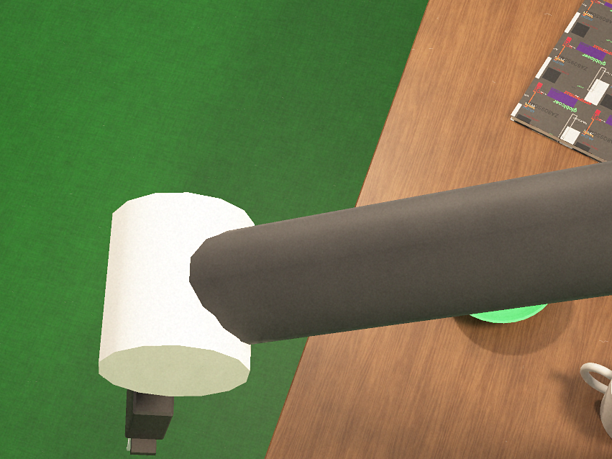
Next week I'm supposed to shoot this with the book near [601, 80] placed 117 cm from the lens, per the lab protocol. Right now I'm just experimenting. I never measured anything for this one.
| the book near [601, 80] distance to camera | 155 cm |
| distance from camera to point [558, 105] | 154 cm |
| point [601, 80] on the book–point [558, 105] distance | 7 cm |
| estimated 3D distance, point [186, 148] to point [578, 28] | 99 cm |
